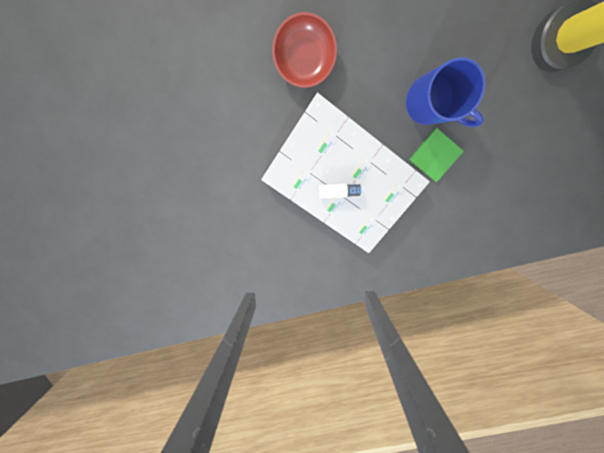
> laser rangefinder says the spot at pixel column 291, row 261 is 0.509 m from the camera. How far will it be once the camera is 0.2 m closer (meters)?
0.309 m
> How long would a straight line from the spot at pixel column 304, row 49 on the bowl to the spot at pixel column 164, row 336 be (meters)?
0.636 m
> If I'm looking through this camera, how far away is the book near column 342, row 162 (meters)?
0.419 m
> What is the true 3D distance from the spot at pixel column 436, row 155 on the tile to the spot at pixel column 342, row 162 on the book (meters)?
0.17 m
